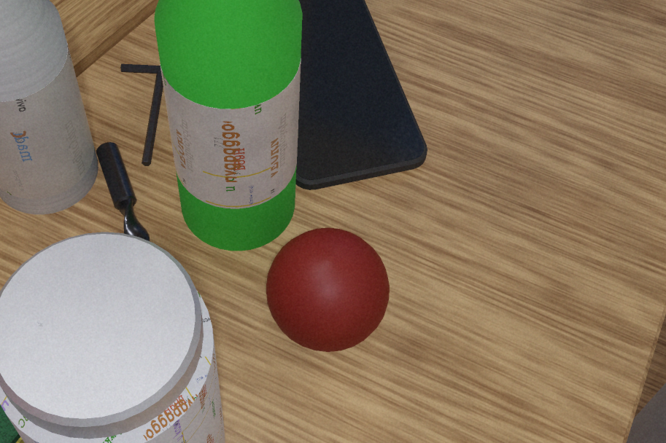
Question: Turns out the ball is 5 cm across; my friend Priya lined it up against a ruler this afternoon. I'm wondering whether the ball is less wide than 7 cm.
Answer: yep

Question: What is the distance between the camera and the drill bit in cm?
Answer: 44

